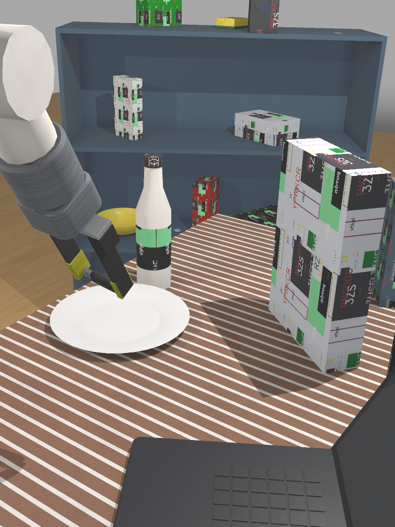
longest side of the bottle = 22.6 cm
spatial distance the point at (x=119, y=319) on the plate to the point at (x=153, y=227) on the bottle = 16.1 cm
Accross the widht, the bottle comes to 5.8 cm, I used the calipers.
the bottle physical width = 5.8 cm
